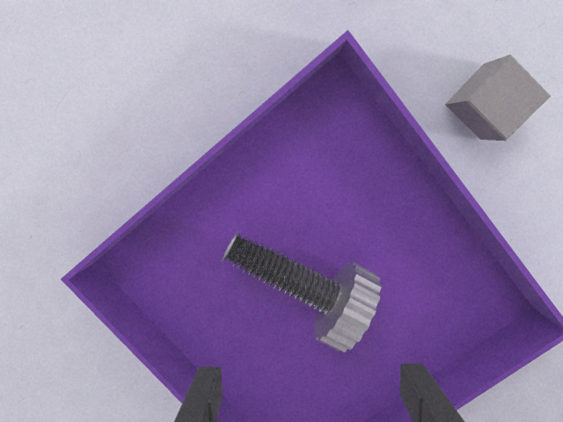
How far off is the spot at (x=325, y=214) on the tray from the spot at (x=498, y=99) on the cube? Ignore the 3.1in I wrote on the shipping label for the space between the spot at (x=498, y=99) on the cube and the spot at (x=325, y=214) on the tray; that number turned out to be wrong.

4.3in

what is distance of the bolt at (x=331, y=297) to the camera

8.5in

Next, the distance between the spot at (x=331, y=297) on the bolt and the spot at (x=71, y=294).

6.6in

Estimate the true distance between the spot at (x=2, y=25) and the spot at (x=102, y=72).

2.4in

